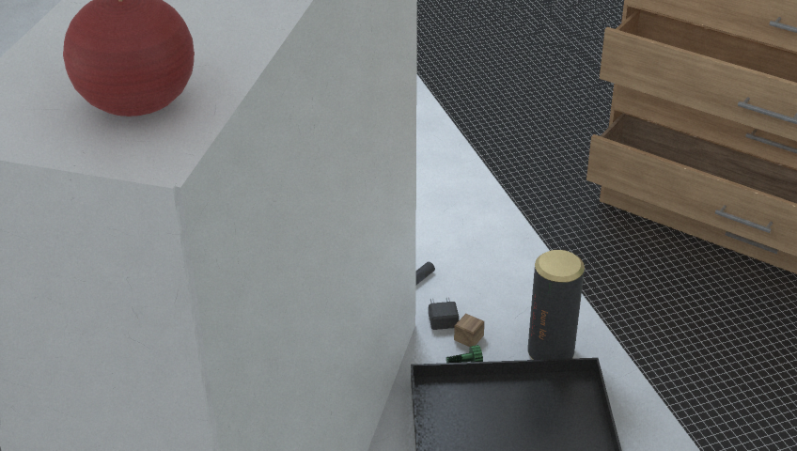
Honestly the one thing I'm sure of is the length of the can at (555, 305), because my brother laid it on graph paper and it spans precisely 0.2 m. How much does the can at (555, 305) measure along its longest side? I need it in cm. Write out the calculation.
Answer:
Physical span = 20.0 cm (your figure)
So the length is 20.0 cm.
